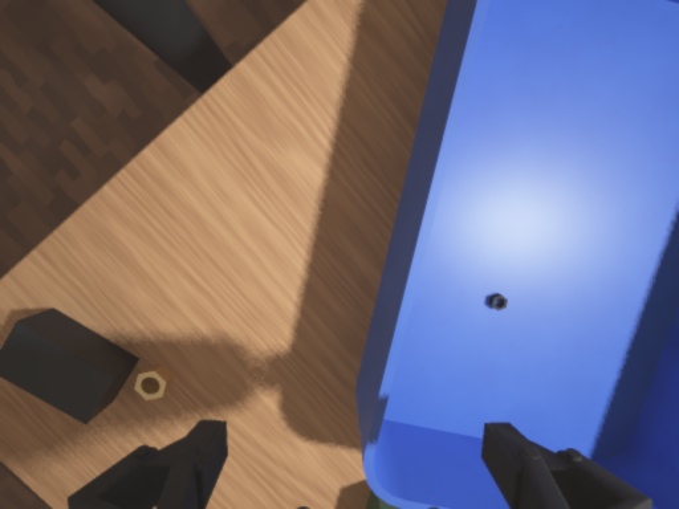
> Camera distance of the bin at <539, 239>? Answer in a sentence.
Along the camera's viewing axis, the bin at <539, 239> is 8.4 inches out.
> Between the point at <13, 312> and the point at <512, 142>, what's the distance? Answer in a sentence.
Taking depth into account, the point at <13, 312> and the point at <512, 142> are 13.7 inches apart.
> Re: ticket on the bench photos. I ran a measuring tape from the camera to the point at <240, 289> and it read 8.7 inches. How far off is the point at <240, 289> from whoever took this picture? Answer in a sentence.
The distance from the camera to the point at <240, 289> is 8.7 inches.
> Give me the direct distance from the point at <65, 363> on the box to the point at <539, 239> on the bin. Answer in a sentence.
The direct distance between the point at <65, 363> on the box and the point at <539, 239> on the bin works out to 12.2 inches.
